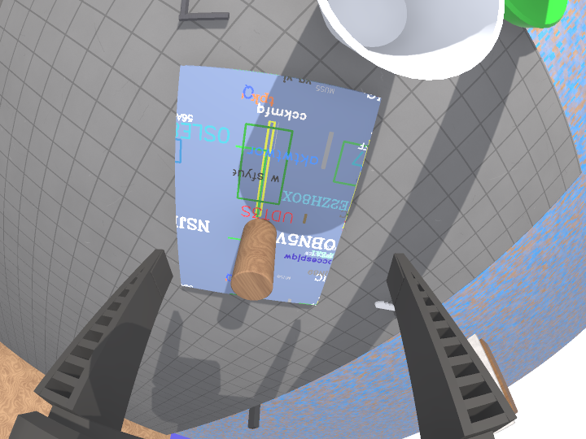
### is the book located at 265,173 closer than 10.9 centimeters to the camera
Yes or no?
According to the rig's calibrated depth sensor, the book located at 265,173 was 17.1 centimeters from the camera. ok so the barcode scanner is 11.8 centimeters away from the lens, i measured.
No.

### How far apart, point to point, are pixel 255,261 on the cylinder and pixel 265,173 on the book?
5.5 centimeters.

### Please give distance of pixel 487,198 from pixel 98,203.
30.8 centimeters.

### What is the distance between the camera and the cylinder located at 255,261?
15 centimeters.

